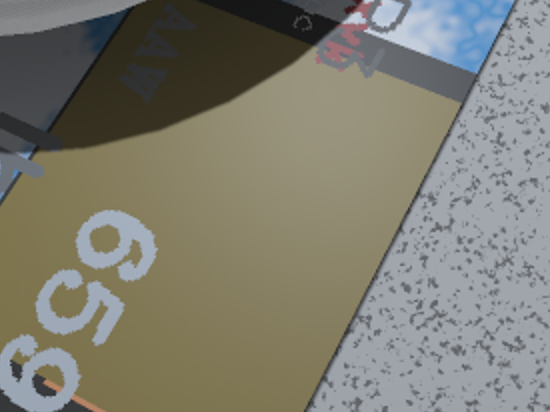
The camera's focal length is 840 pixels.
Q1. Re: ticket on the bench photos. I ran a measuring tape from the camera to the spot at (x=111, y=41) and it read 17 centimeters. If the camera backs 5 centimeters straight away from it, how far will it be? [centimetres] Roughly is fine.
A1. 22

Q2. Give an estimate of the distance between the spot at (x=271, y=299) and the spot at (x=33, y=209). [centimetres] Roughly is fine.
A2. 5

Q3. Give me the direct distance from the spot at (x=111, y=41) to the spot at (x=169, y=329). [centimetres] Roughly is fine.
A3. 6

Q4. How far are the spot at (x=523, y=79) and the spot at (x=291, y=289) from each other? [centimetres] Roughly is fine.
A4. 6

